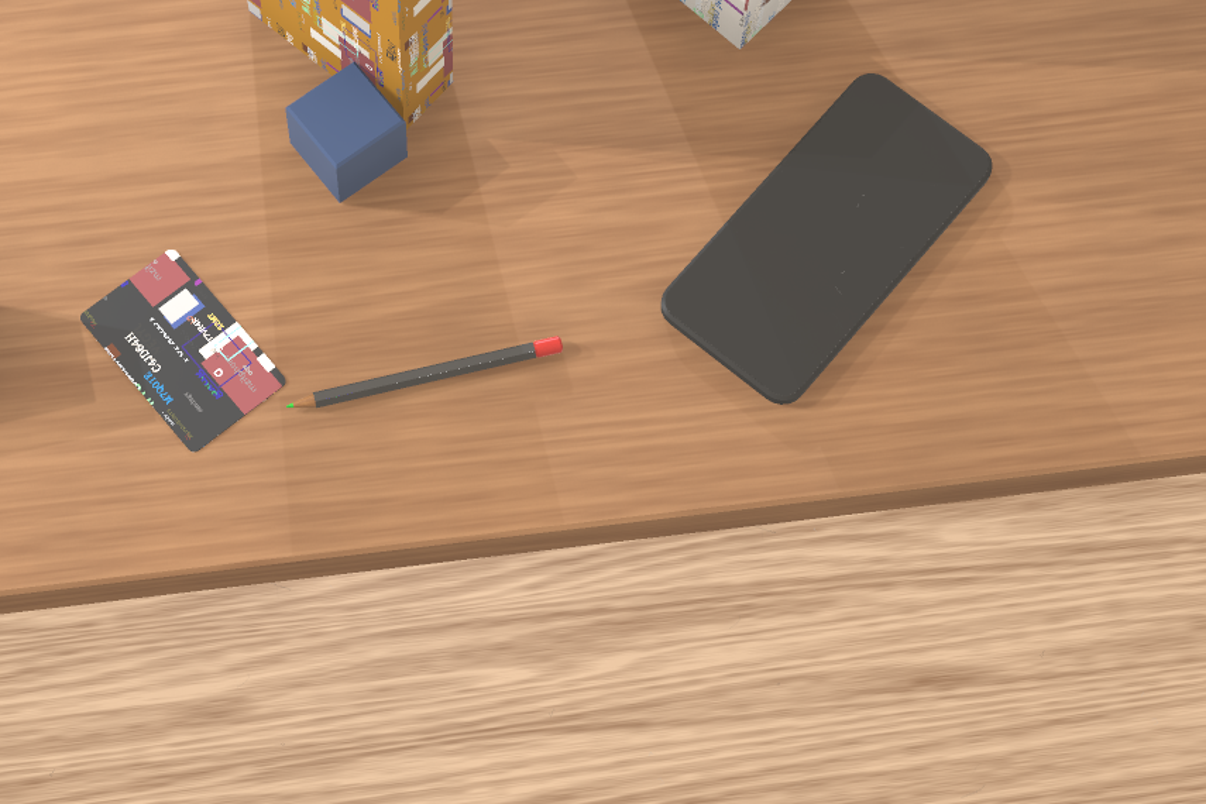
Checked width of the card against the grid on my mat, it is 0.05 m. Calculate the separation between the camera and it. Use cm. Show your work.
True size = 5.0 cm (your figure)
Edge pixels: (137, 388), (227, 311)
Size in pixels = √((227 - 137)² + (388 - 311)²) = 118 px
Focal length ≈ 2800 px
Depth = focal length × true size / size in pixels = 2800 × 5.0 / 118 = 118.6 cm
